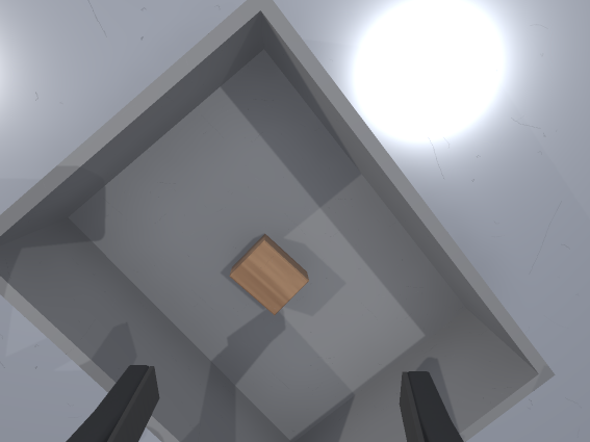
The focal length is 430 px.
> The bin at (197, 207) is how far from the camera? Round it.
0.24 m.
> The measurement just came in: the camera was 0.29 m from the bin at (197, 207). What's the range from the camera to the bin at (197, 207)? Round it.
0.29 m.
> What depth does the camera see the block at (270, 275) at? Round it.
0.28 m.
